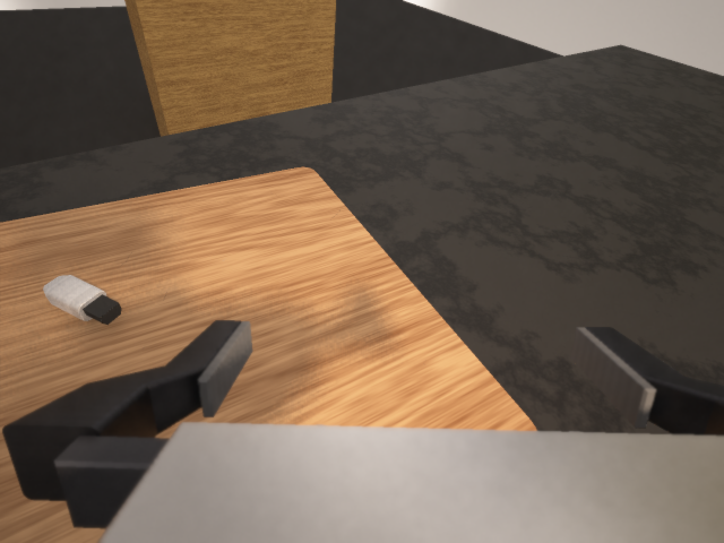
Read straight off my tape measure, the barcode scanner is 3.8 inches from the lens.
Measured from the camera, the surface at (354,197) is 14 inches away.
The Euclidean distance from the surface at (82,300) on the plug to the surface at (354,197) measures 9 inches.
